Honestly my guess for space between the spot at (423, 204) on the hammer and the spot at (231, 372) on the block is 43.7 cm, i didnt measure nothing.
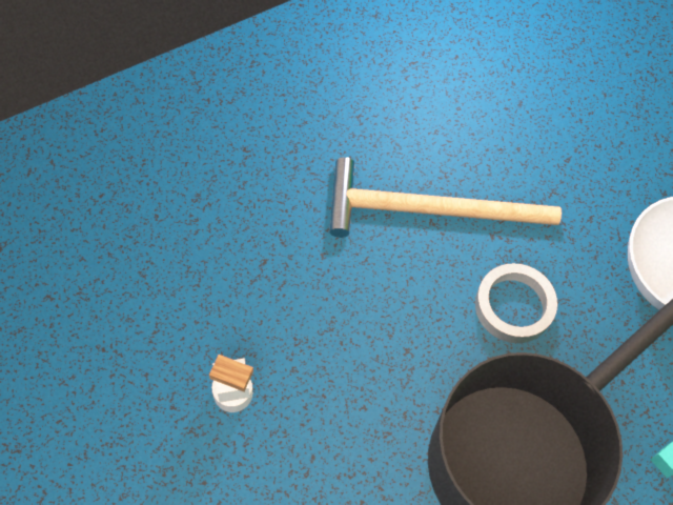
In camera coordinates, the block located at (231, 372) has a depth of 102 cm.
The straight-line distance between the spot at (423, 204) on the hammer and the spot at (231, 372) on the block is 35.7 cm.
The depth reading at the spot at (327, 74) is 131.3 cm.
